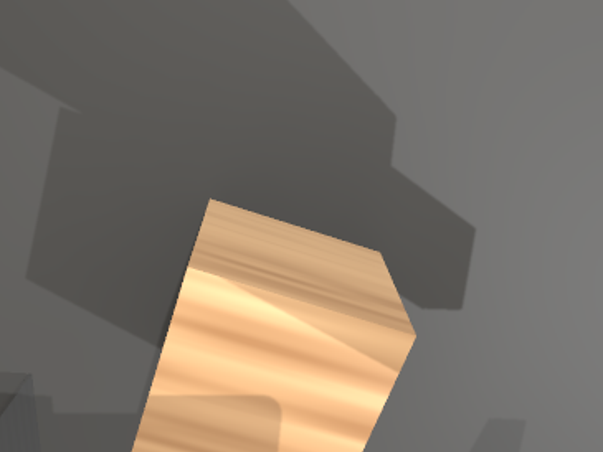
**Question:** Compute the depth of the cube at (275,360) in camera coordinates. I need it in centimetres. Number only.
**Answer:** 11

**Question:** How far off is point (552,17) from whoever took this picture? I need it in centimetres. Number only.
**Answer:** 13.4

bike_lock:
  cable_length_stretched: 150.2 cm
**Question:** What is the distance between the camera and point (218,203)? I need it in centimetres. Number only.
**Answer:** 14.1

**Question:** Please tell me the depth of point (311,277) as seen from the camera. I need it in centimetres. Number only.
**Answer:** 11.8

